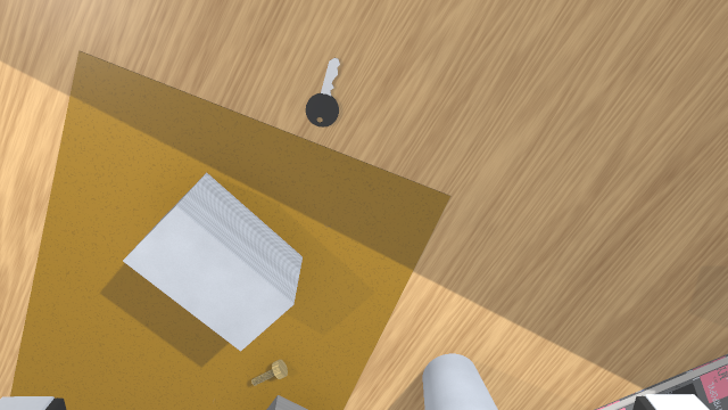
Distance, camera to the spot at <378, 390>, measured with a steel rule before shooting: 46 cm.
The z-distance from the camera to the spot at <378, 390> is 46 cm.
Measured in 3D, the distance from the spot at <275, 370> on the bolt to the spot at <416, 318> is 13.4 cm.
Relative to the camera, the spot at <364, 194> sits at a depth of 38.7 cm.
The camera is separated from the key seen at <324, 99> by 35.7 cm.
